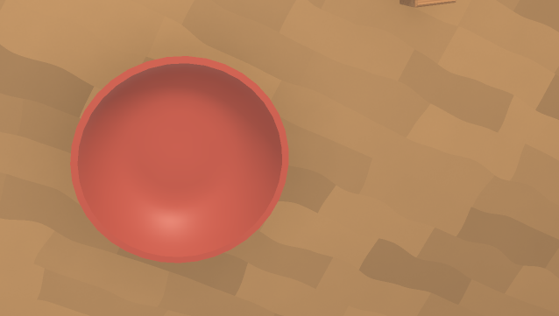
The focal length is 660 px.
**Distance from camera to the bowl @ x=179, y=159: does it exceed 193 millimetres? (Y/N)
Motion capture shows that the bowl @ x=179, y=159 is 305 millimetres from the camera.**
Y

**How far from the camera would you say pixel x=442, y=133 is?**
336 millimetres

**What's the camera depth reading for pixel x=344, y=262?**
346 millimetres

